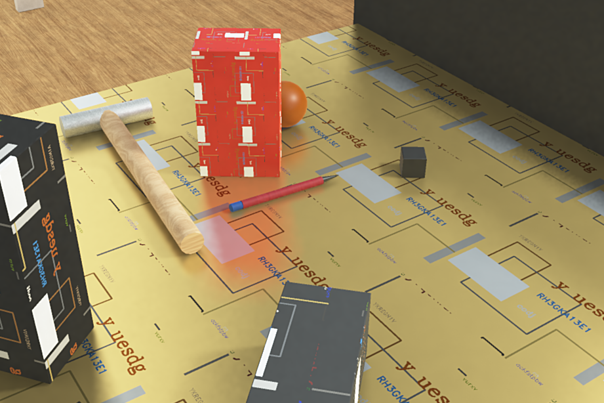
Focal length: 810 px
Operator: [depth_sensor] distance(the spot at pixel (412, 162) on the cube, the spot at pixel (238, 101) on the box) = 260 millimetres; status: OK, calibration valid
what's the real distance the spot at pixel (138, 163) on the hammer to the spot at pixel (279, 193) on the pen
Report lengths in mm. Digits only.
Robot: 203
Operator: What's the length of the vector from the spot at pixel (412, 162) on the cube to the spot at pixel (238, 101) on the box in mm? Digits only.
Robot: 260
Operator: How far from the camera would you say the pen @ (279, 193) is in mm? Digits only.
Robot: 1107
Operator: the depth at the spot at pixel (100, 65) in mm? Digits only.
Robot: 4013
